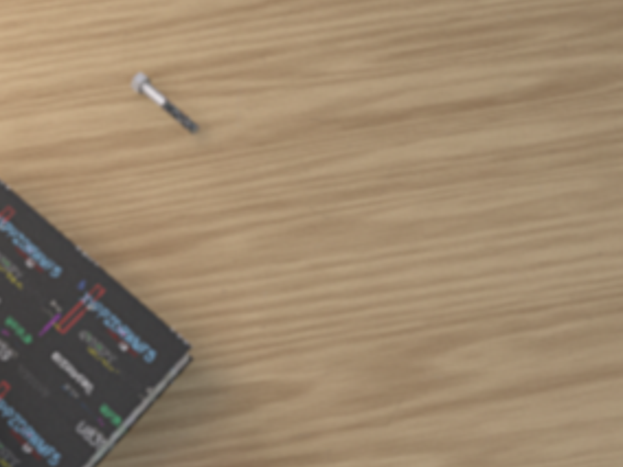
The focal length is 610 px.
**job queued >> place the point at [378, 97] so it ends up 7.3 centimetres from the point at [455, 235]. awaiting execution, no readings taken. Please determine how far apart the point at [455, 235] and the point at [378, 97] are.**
approximately 8.9 centimetres

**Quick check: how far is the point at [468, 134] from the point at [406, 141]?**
approximately 3.4 centimetres

